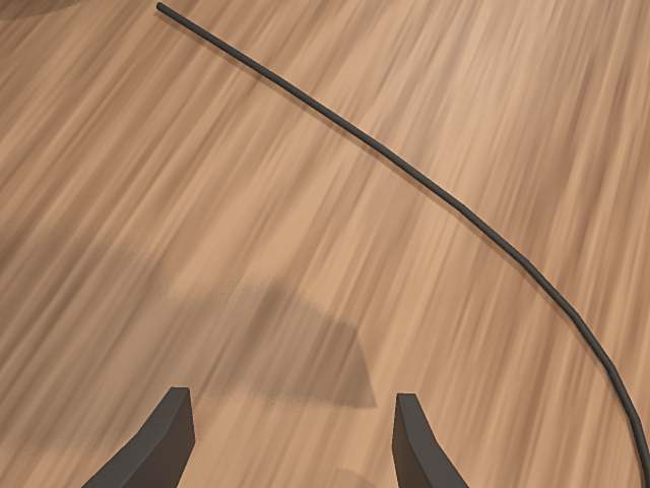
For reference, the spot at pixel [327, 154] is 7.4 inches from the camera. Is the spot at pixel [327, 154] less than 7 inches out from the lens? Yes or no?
no

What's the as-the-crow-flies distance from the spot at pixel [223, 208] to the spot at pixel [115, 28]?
4.3 inches

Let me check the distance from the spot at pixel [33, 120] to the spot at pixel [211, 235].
3.8 inches

